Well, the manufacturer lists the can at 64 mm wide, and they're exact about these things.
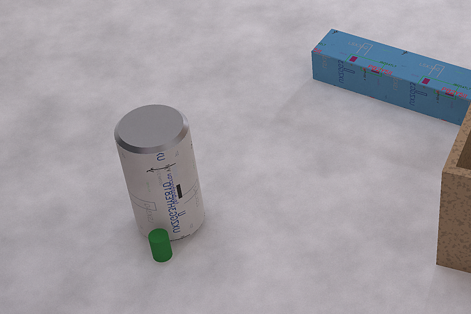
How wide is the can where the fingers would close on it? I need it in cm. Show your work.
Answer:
Physical size = 6.4 cm (as stated)
No estimate is needed, so the answer is 6.4 cm.
